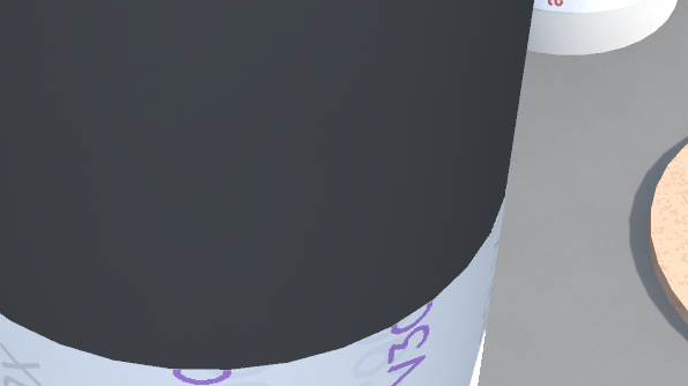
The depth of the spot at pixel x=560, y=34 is 0.543 meters.
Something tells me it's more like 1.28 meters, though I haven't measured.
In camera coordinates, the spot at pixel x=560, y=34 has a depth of 0.543 meters.
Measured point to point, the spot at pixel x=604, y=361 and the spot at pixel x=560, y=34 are 0.107 meters apart.
